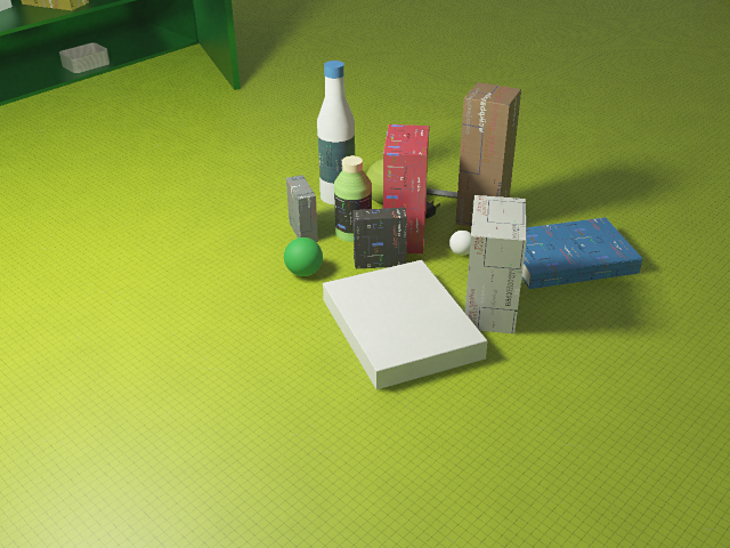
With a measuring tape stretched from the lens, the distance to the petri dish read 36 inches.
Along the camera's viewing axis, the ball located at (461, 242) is 47 inches out.
